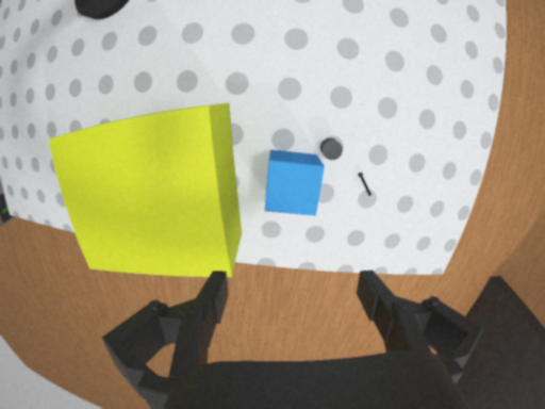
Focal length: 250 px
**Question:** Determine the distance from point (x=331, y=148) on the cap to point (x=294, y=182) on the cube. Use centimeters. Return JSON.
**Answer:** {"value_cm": 5.8}

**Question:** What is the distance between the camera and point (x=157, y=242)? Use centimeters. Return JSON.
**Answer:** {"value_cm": 21.3}

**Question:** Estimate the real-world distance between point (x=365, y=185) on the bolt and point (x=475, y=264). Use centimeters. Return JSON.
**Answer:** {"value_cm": 148}

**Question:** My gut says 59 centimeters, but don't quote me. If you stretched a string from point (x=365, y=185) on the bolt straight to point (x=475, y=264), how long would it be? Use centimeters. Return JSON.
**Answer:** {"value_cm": 148}

